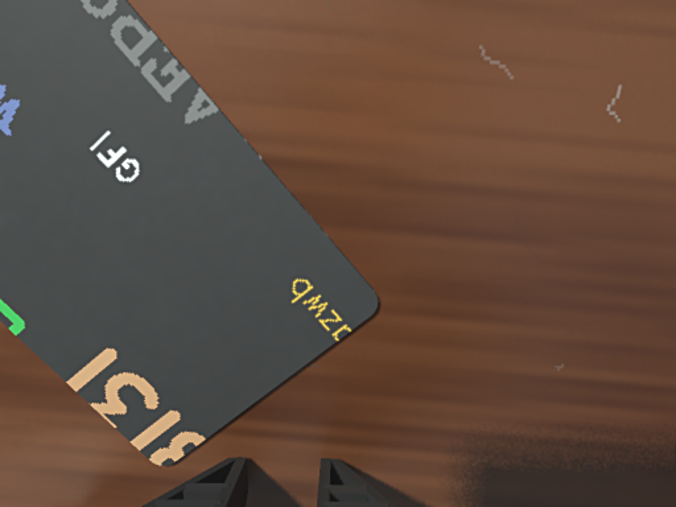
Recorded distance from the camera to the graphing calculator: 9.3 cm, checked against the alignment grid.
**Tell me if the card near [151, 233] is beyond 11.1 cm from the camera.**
No.

